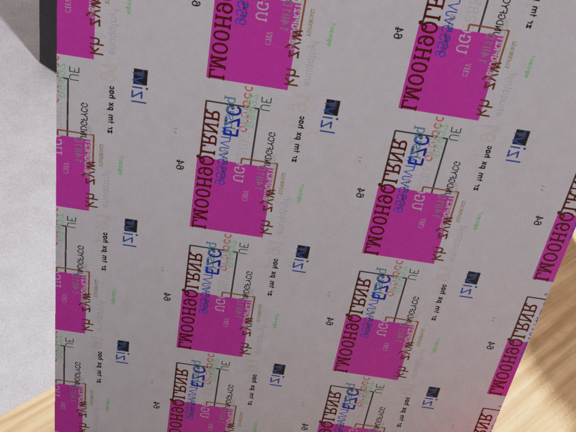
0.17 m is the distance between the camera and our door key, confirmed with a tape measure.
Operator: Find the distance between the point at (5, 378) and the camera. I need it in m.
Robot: 1.51 m
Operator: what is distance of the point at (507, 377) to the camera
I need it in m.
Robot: 0.43 m
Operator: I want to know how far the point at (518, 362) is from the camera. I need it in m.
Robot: 0.424 m
